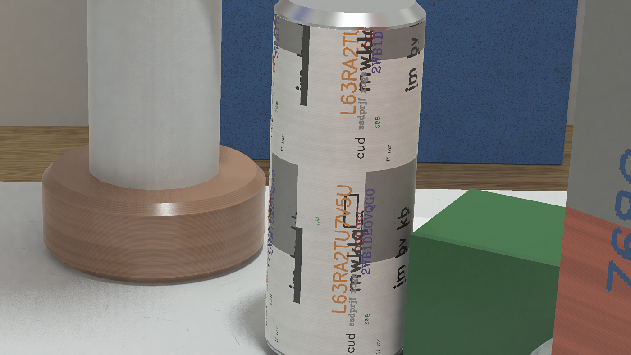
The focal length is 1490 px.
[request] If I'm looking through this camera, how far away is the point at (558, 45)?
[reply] 267.3 cm.
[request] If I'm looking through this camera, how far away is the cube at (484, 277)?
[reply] 51.7 cm.
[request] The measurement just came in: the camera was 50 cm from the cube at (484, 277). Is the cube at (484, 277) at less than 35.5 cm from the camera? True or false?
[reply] False.
